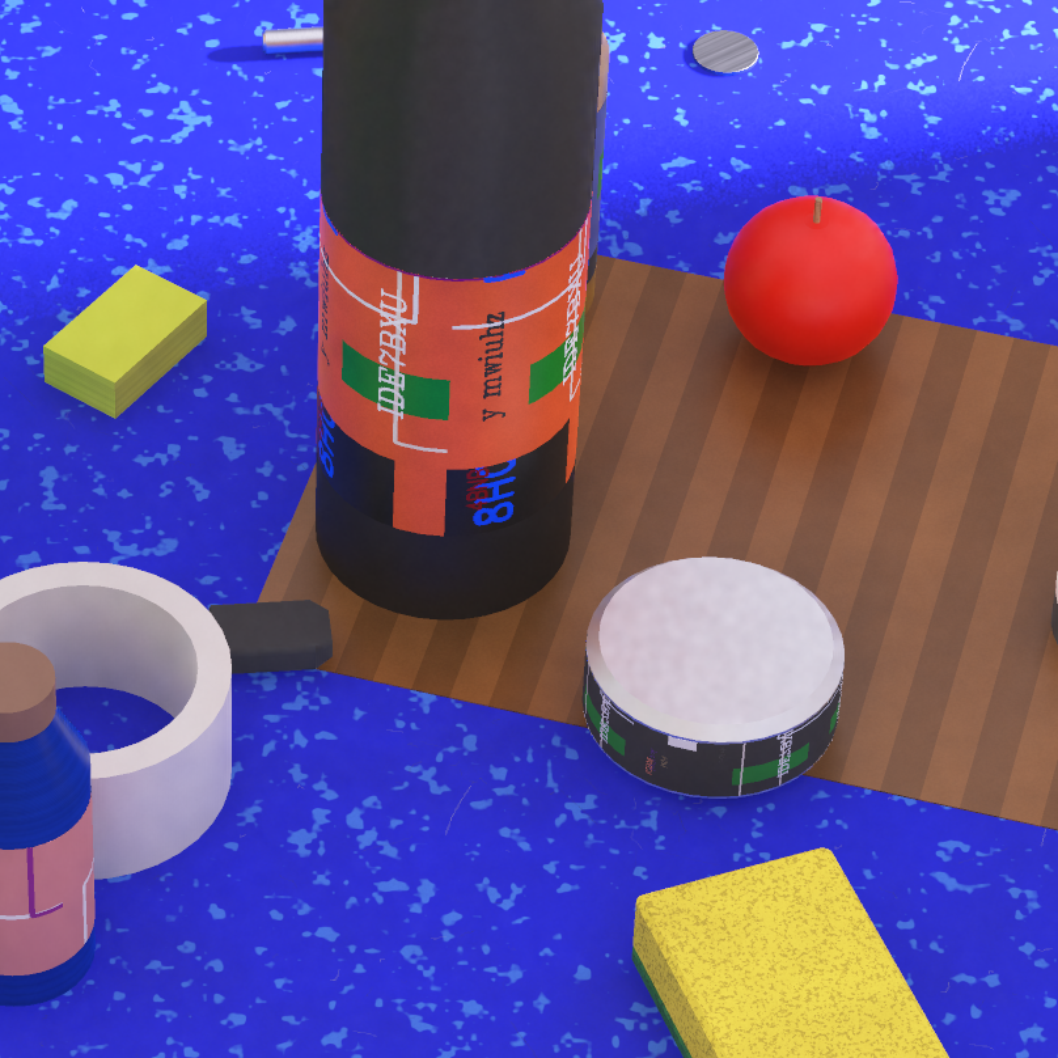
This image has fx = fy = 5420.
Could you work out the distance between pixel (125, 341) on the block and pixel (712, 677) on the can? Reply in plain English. It comes to 0.9ft.
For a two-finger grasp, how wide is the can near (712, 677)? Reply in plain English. 0.3ft, roughly.
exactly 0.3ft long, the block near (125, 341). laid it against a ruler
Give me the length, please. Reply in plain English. It's 0.3ft, as stated.
